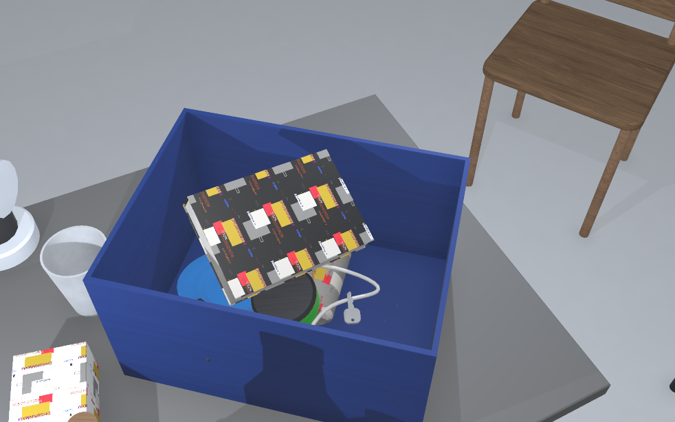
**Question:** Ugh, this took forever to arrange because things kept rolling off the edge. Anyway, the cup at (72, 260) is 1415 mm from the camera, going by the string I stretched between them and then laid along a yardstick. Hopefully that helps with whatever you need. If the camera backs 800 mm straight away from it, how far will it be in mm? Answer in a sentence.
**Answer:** Going by the figure you gave, it's 2215 mm.

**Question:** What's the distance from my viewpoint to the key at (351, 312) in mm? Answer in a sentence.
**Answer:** The depth is 1266 mm.

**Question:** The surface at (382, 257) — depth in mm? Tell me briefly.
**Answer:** Depth: 1519 mm.

